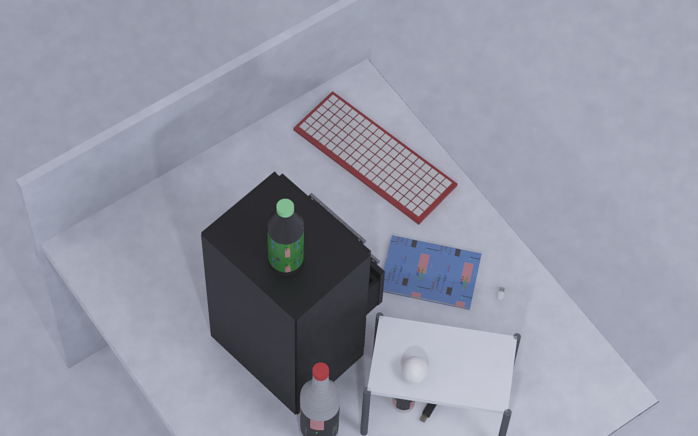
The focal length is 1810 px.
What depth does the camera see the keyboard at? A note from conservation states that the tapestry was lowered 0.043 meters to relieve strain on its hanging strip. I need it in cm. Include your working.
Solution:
Actual size ≈ 35.7 cm
Endpoints: (312, 109), (438, 204)
Size in pixels = √((438 - 312)² + (204 - 109)²) = 158 px
Depth = focal length · actual size / size in pixels = 1810 · 35.7 / 158 = 409.0 cm
